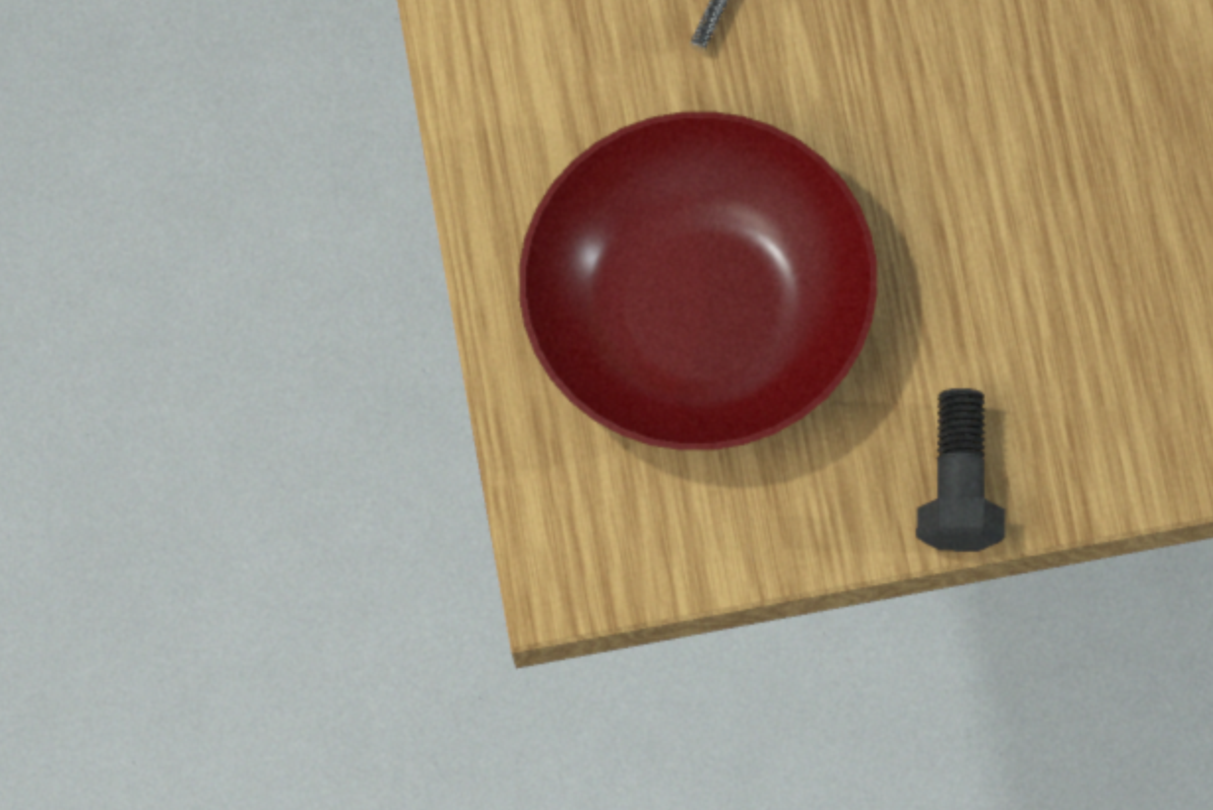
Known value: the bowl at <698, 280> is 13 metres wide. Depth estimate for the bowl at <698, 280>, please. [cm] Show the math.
13 metres can't be right, so I'll go by the picture.
Actual size ≈ 14.7 cm
Opposite edges: (518, 280), (877, 280)
Size in pixels = 877 − 518 = 359 px
Focal length ≈ 4270 px
Depth = focal length × actual size / size in pixels = 4270 × 14.7 / 359 = 174.8 cm
